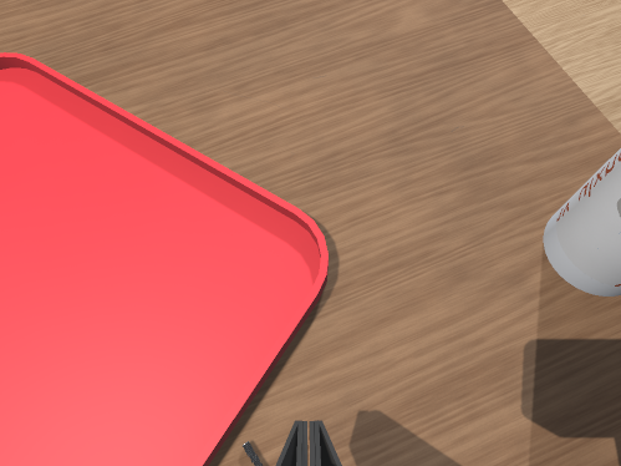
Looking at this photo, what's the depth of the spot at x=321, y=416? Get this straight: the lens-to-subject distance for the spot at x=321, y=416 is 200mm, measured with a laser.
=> 200mm
